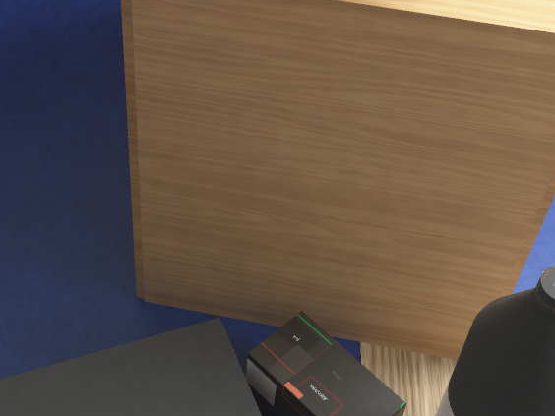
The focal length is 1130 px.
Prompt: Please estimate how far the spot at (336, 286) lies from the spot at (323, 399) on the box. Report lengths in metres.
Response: 0.115 m

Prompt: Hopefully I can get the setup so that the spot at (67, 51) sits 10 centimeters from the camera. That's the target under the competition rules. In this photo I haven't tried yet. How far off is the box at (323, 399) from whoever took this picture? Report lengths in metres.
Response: 0.941 m

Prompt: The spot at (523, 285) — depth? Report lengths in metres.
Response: 1.13 m

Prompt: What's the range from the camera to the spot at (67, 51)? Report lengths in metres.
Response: 1.287 m

